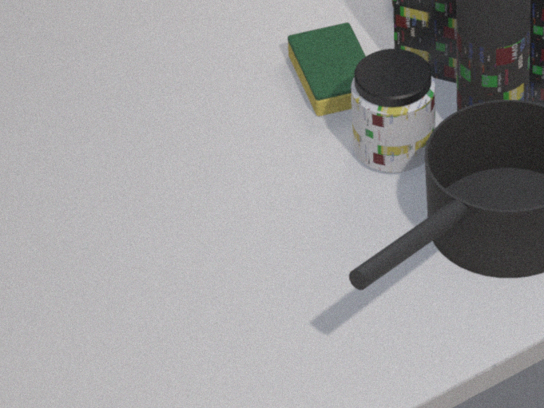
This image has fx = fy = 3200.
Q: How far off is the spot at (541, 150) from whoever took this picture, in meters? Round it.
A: 3.3m.
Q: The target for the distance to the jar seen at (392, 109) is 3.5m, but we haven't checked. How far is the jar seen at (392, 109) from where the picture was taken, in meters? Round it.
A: 3.3m.
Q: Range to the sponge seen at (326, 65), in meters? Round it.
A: 3.5m.
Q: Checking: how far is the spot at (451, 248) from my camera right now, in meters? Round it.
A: 3.3m.
